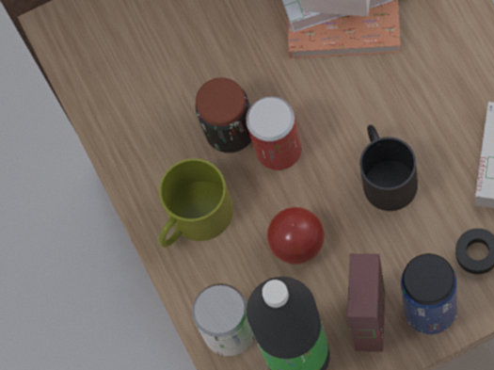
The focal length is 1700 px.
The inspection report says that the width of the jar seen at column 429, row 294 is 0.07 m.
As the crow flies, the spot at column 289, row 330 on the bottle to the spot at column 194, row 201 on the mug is 0.38 m.
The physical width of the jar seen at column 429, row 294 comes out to 0.07 m.
